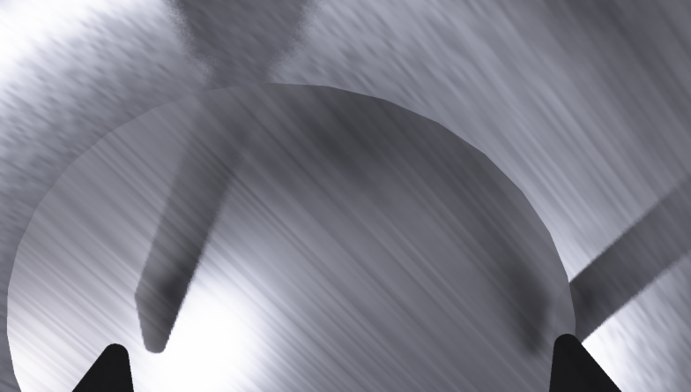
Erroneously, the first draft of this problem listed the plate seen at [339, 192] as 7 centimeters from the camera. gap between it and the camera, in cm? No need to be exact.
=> Maybe 9 centimeters.
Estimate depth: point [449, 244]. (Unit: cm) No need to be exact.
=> About 9 centimeters.
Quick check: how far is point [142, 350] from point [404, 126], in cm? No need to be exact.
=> Straight line: 6 centimeters.
